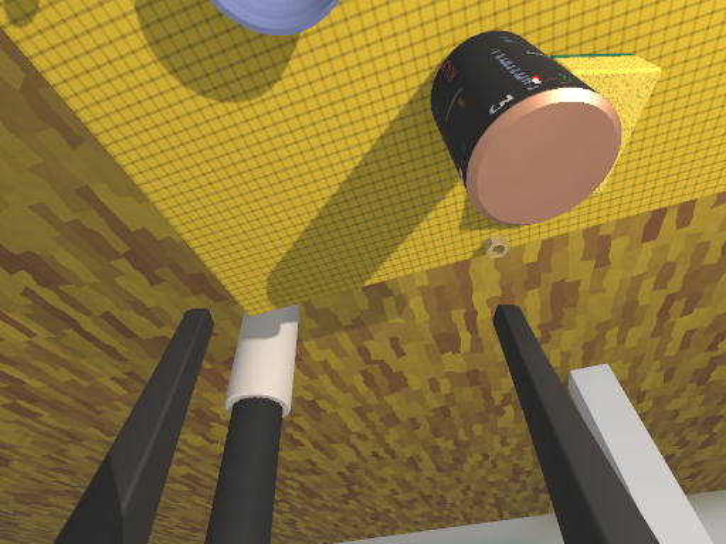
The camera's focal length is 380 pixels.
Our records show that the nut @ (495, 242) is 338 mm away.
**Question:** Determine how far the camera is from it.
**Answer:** The depth is 338 mm.

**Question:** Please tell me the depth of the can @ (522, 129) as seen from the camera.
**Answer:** The depth is 165 mm.

